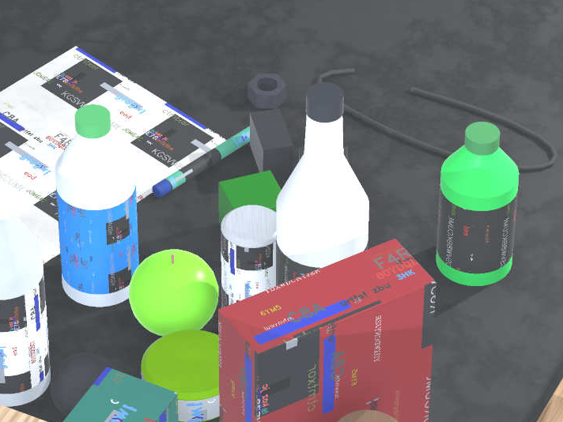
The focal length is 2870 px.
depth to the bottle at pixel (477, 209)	2.5 metres
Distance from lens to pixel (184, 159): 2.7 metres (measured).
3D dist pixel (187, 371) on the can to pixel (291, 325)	0.2 metres
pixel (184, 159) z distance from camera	2.7 metres
